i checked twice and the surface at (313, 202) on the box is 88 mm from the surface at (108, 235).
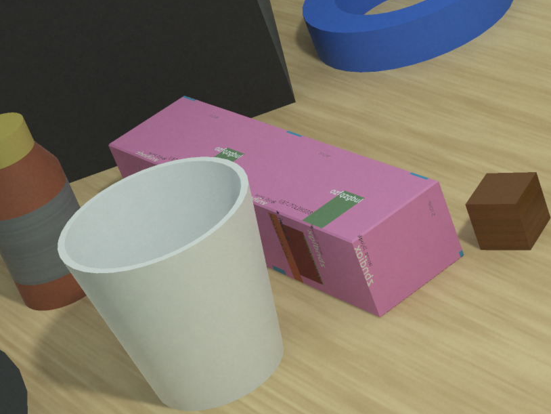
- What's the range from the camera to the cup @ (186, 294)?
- 709 mm
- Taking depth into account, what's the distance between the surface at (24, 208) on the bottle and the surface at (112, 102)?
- 133 mm
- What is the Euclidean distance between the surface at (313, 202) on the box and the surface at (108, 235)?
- 88 mm
